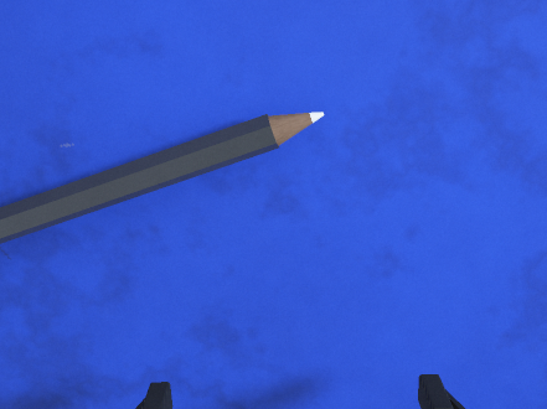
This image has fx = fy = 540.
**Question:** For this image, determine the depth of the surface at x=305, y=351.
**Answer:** 17.9 cm

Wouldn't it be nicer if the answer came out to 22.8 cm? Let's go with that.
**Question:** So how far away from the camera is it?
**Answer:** 17.9 cm

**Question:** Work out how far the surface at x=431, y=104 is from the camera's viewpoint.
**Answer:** 15.1 cm

